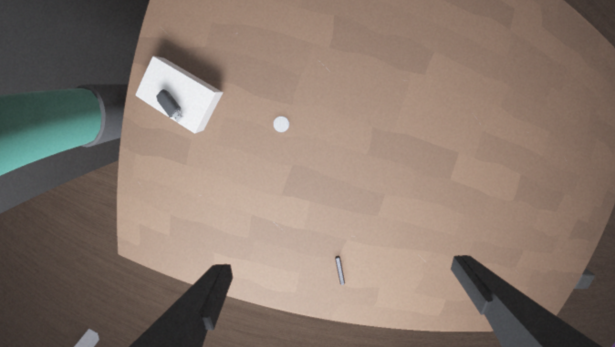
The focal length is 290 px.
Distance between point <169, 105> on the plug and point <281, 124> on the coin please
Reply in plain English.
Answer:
About 13.3 cm.
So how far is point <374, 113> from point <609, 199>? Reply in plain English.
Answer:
Close to 55.8 cm.
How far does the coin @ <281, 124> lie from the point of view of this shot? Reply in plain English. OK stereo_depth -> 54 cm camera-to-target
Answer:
You said it's 54 cm.
